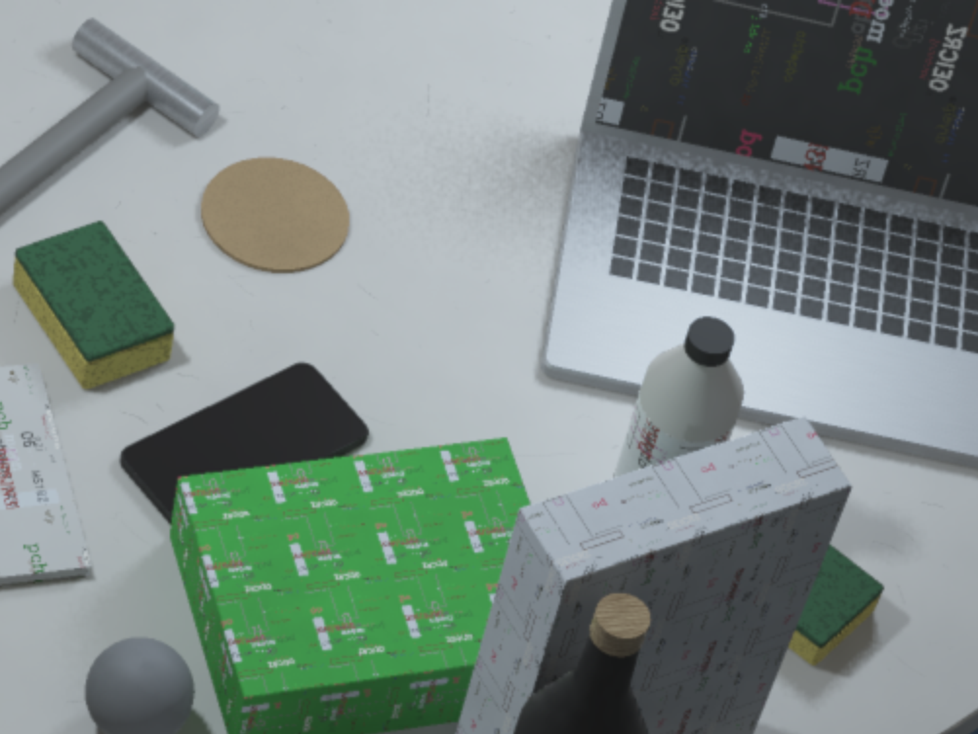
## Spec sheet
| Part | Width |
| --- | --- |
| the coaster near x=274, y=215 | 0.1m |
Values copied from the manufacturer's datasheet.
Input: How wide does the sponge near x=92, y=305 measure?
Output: ~0.07m
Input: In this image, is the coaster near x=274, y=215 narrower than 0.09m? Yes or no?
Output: no
